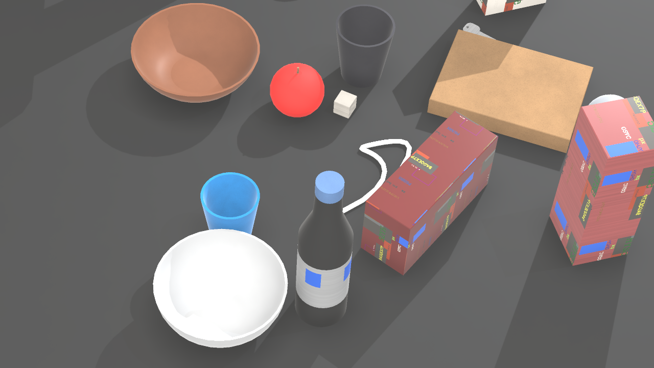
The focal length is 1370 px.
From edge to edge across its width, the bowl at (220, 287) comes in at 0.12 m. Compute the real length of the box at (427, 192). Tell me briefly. 0.16 m.
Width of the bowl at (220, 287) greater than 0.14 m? no
